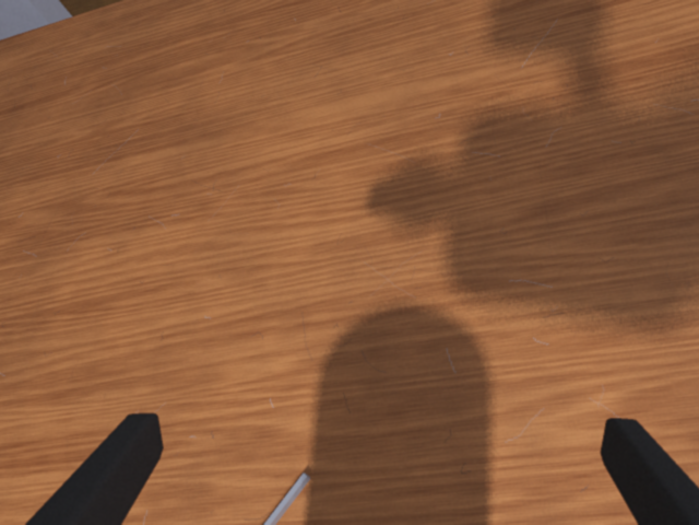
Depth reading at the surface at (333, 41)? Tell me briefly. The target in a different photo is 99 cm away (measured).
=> About 36 cm.
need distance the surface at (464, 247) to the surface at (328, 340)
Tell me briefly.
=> It's about 8 cm.
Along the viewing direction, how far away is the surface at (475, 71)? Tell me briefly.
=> Estimated at 30 cm.
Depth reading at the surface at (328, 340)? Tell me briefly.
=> It's about 24 cm away.
